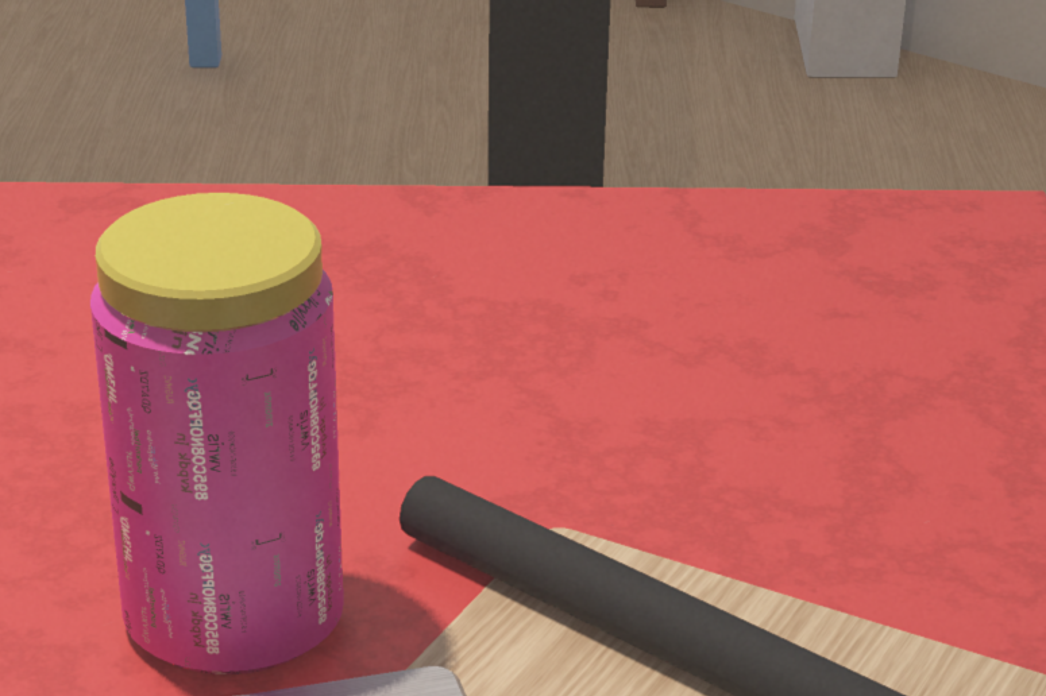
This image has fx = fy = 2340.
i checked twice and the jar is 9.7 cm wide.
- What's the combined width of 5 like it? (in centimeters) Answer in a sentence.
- That comes to 48.5 cm.
